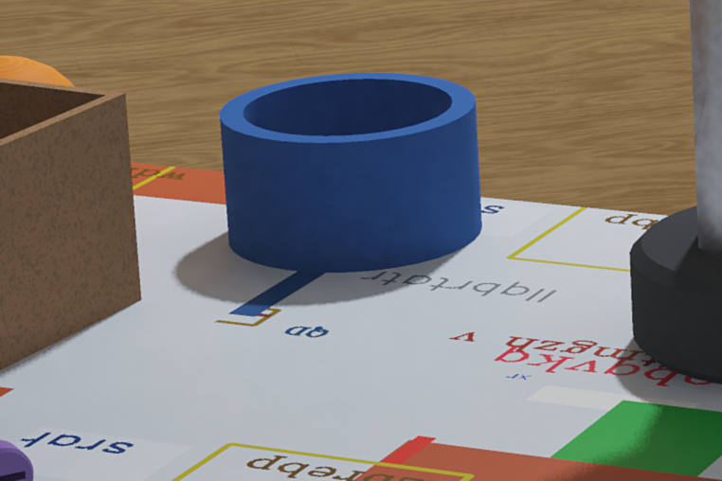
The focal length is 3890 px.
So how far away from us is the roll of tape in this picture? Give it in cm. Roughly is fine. 137 cm
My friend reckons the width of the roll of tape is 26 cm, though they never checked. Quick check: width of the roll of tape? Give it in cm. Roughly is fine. 9 cm
